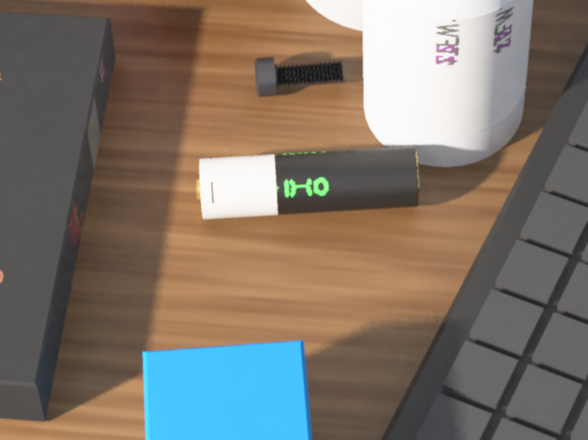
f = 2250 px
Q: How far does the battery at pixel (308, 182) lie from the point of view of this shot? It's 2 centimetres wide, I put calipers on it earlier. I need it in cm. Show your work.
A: Real span ≈ 2.0 cm (given)
Edges: (305, 153), (309, 212)
Span in the image = √((309 − 305)² + (212 − 153)²) = 59 px
Depth = focal length × real span ÷ span in the image = 2250 × 2.0 ÷ 59 = 76.3 cm
